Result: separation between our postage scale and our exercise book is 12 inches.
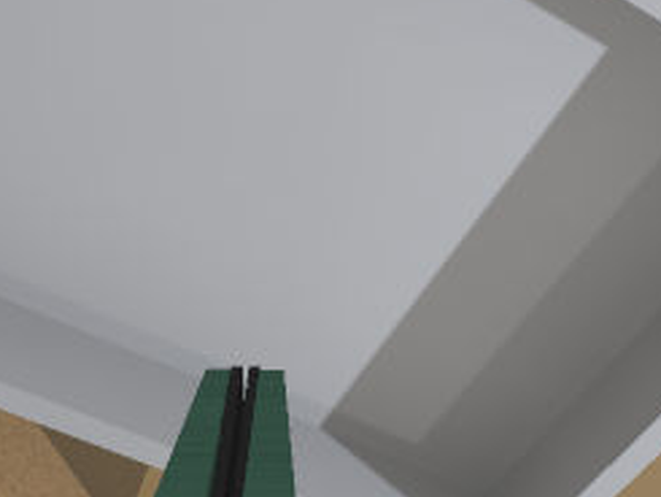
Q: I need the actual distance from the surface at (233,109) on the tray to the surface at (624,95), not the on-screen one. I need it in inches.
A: 3.2 inches
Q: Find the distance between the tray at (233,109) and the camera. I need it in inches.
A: 7.5 inches
